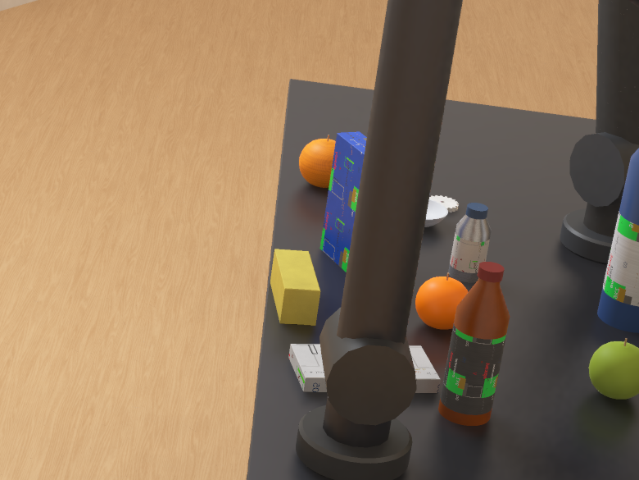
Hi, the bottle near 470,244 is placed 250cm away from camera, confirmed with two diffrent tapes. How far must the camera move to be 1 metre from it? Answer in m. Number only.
1.5
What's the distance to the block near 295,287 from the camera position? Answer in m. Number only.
2.31
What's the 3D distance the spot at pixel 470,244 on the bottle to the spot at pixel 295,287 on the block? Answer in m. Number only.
0.31
